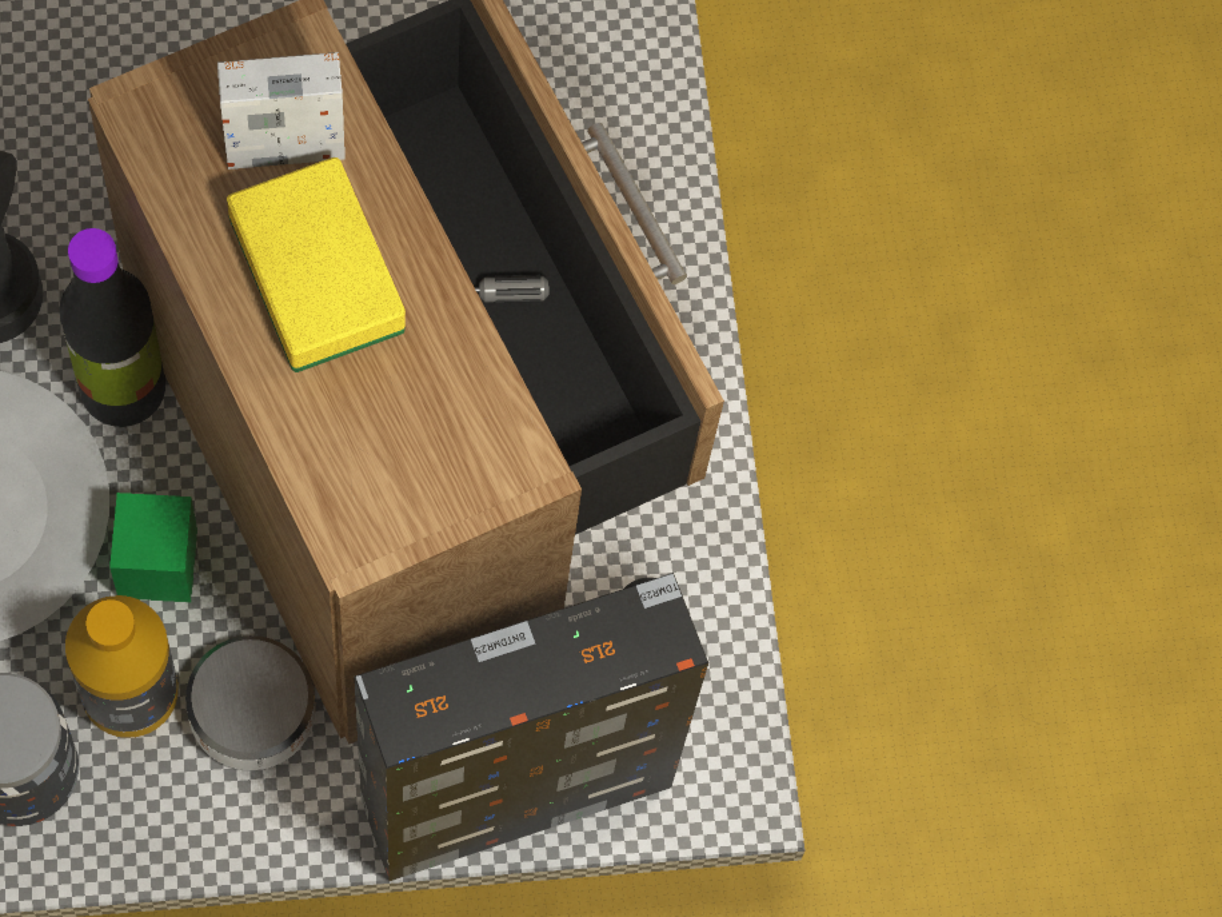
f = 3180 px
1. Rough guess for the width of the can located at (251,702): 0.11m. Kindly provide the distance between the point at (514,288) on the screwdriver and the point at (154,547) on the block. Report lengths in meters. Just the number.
0.3
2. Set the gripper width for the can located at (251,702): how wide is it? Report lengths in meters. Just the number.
0.08
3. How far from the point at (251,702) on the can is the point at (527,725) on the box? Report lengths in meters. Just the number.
0.31
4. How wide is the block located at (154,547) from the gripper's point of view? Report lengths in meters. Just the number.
0.05
